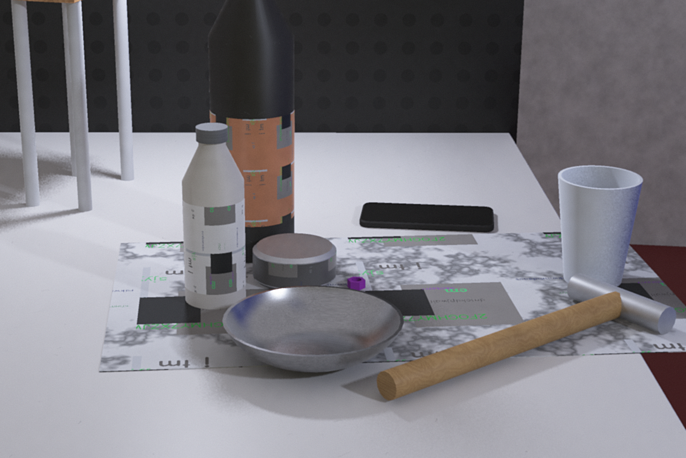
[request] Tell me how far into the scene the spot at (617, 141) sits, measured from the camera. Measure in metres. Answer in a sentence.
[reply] The depth is 3.98 m.
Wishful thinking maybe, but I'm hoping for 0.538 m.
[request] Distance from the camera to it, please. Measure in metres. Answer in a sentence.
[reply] Its depth is about 3.98 m.
